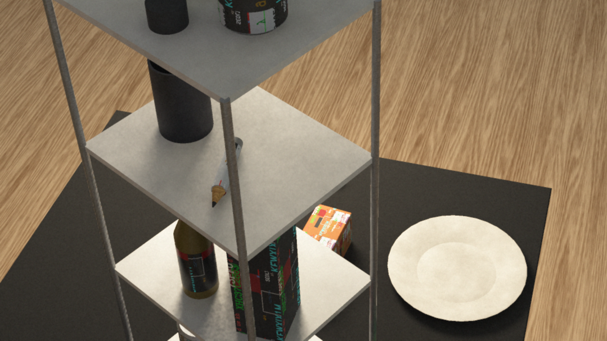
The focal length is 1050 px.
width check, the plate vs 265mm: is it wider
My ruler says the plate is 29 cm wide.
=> yes
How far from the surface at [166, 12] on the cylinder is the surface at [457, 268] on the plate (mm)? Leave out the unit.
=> 1085
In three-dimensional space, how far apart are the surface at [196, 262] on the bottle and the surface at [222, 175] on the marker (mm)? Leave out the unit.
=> 230
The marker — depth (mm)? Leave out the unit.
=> 1553
